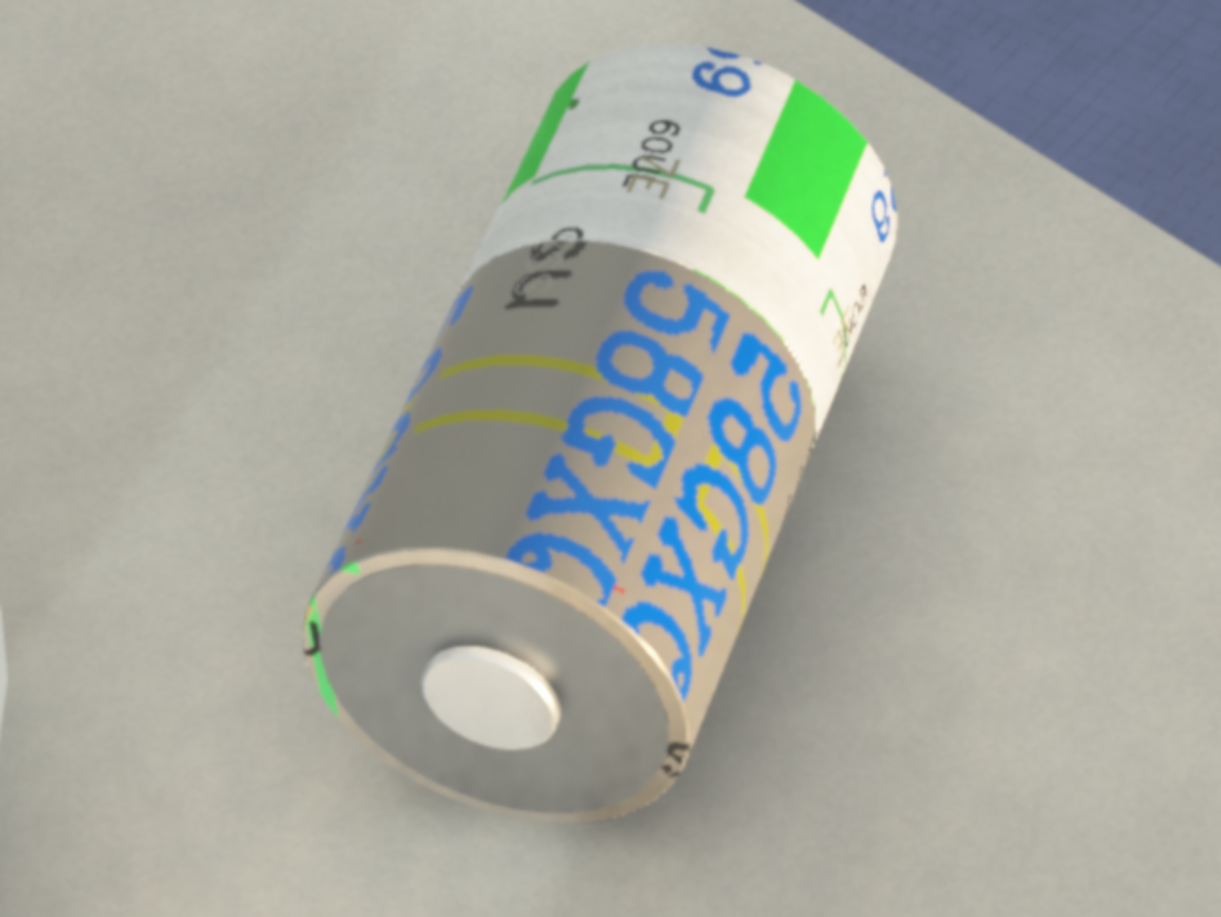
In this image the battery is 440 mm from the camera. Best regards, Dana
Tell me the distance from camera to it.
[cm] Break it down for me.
Depth = 44.0 cm (your figure)
There's nothing to calculate: the depth is 44.0 cm.
